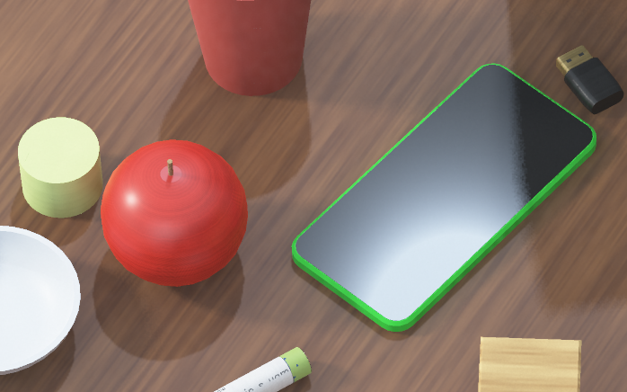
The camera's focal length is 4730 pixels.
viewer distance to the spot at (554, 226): 2.32m
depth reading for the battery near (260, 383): 2.25m
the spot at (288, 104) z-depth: 2.36m
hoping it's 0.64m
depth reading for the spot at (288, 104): 2.36m
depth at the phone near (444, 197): 2.32m
